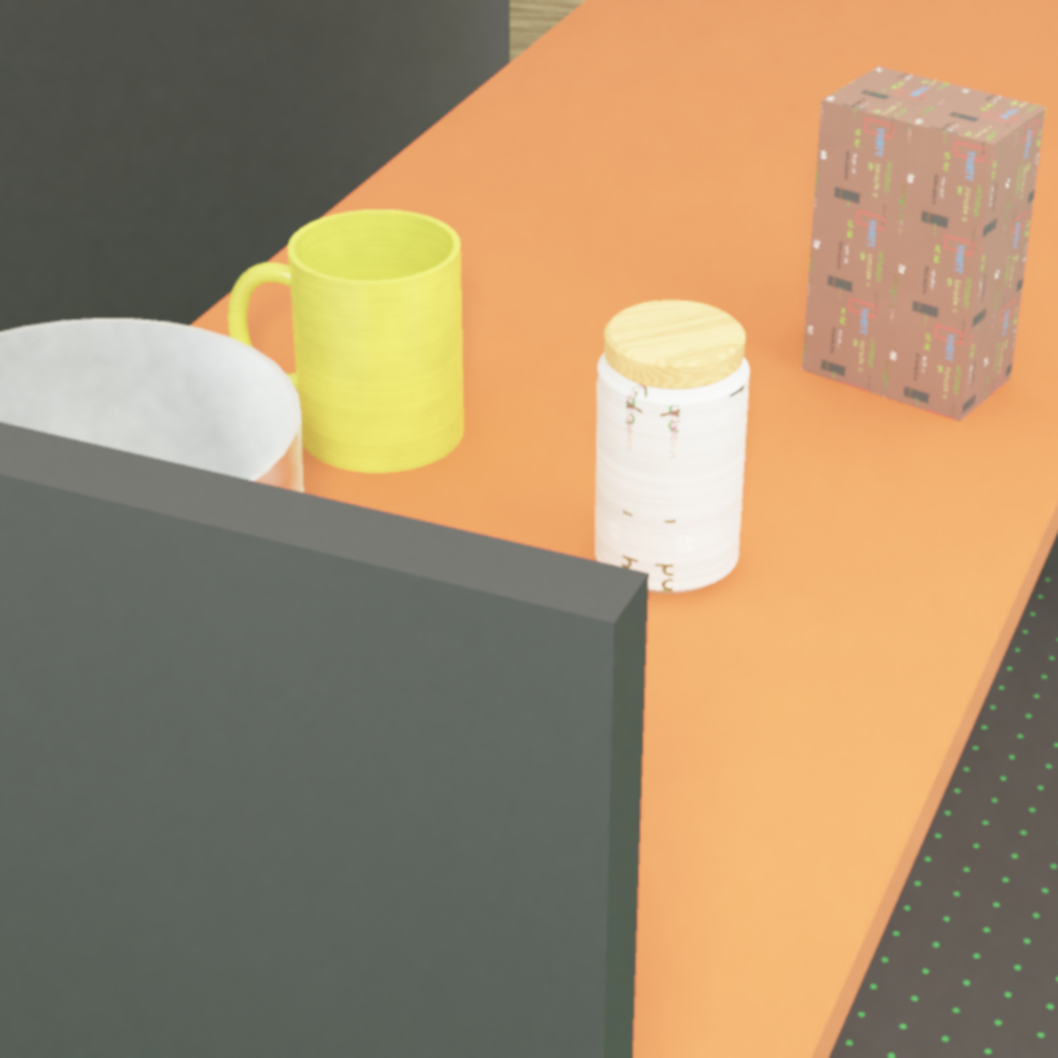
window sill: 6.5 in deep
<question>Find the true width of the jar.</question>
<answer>2.7 in or so.</answer>
